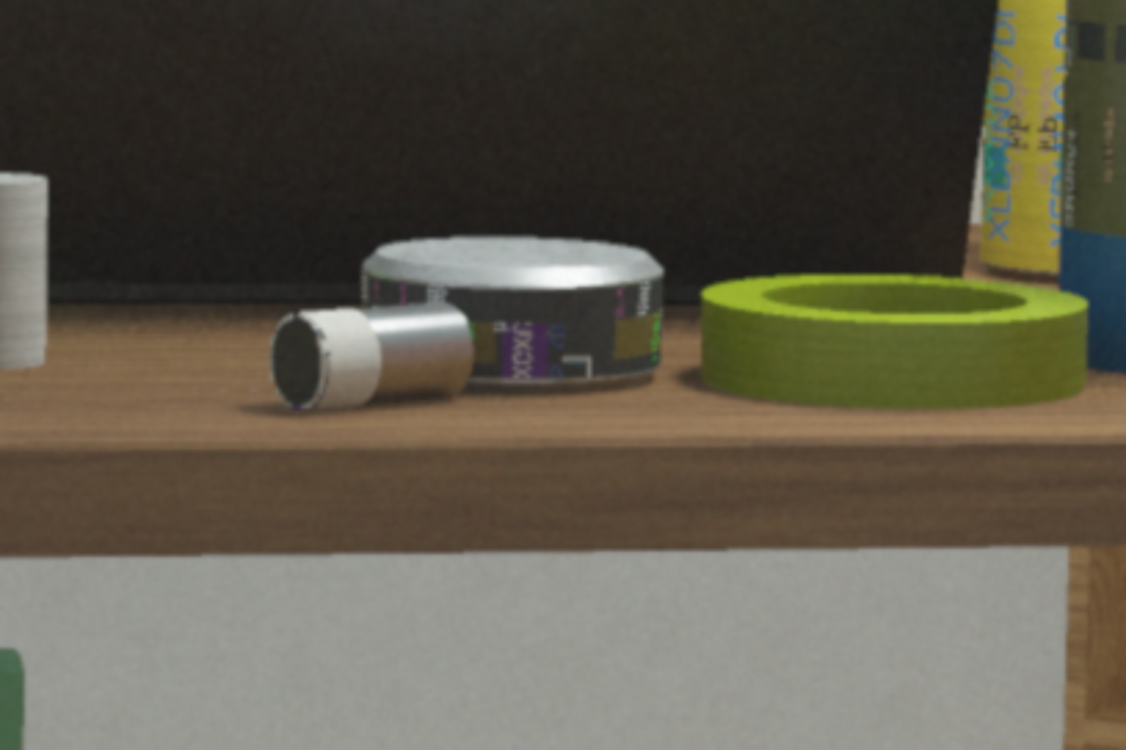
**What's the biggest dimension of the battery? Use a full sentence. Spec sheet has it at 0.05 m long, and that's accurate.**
The longest visible dimension of the battery is 0.05 m.

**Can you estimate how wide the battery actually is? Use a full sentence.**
Measured across, the battery comes to 0.02 m.

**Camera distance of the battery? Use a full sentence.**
The distance between the lens and the battery is 1.17 m.

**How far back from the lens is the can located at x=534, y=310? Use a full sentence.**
Measured from the camera, the can located at x=534, y=310 is 1.2 m away.

